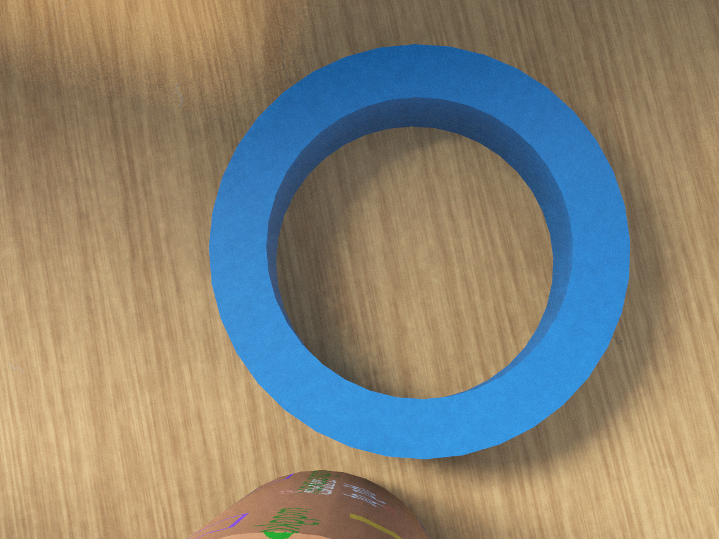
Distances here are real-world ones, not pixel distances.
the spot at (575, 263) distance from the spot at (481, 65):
2.2 in
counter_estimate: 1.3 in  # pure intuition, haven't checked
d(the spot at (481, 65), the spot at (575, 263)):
2.2 in
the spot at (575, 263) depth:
8.7 in
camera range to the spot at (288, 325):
8.6 in
